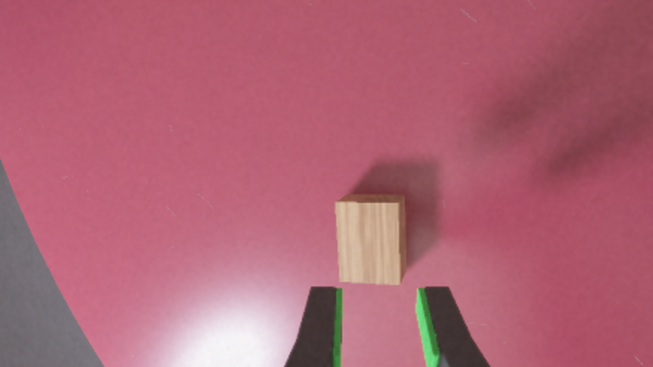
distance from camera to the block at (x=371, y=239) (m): 0.178
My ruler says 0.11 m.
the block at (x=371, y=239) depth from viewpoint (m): 0.11
